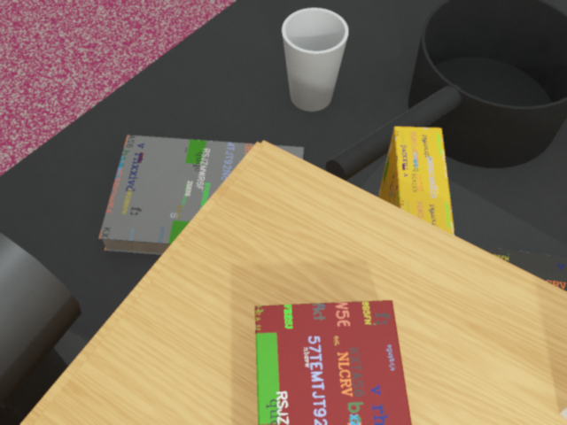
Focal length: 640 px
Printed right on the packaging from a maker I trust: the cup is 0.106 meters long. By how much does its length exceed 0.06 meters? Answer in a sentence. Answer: Going by the figure you gave, it's 0.046 meters.
